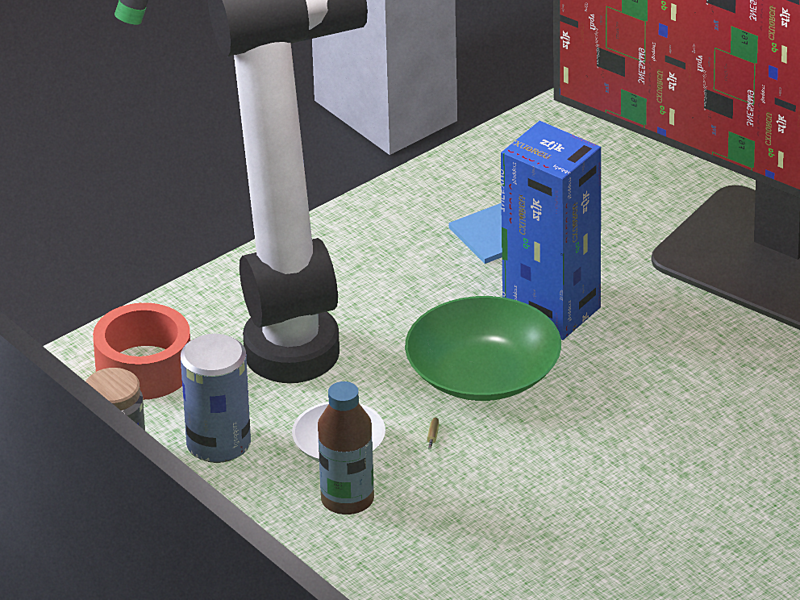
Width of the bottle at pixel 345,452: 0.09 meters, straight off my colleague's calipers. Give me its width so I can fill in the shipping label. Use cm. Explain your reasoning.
Physical size: about 9.0 cm (as stated)
So the width is 9.0 cm.
